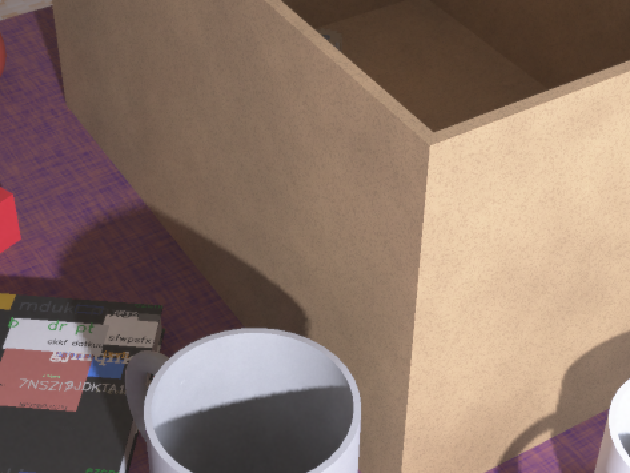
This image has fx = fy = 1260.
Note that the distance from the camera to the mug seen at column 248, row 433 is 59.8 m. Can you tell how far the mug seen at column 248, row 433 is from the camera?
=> I think there's been a mix-up: it looks like 59.8 cm, not 59.8 m.
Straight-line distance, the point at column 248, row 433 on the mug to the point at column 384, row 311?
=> 10.4 cm
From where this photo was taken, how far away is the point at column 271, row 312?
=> 65.6 cm
